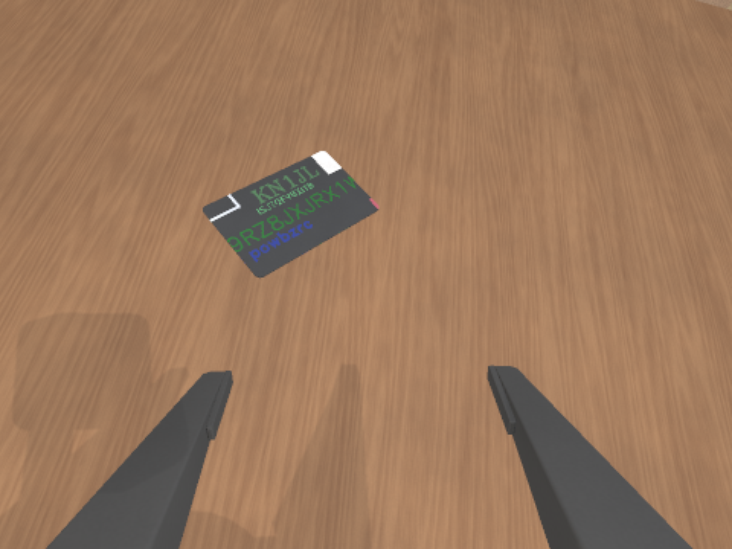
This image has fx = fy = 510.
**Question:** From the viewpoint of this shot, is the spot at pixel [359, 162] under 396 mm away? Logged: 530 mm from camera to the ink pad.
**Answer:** Yes

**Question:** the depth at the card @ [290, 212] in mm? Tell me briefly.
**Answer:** About 286 mm from the camera.

